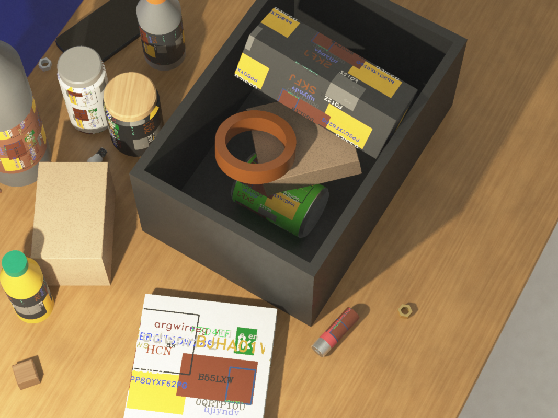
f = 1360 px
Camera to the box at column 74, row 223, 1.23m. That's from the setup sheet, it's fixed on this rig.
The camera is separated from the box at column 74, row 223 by 1.23m.
